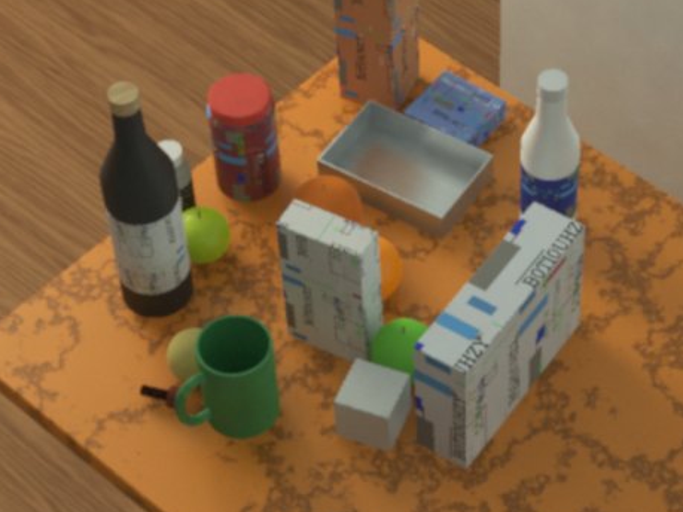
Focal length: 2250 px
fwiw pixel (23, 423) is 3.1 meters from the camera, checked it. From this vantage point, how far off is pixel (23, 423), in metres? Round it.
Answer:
3.1 meters
